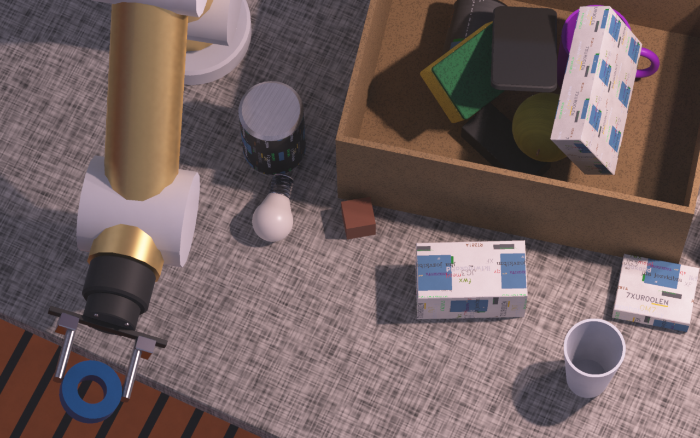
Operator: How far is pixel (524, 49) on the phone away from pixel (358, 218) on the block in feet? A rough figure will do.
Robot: 1ft
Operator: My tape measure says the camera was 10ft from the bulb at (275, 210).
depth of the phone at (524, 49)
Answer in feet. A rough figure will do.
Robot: 10ft
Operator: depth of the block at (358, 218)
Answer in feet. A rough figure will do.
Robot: 10ft
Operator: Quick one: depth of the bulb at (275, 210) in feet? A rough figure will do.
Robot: 10ft
